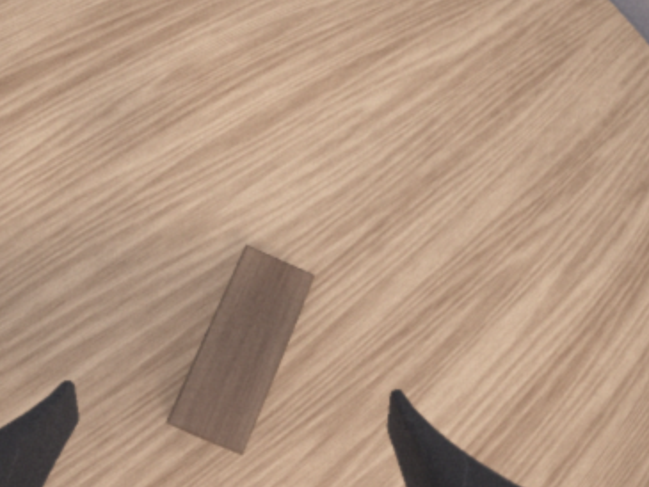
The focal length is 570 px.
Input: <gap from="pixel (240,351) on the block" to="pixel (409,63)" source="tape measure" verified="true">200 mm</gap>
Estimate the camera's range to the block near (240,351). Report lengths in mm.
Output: Approximately 213 mm.
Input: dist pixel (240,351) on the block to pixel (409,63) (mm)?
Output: 200 mm.
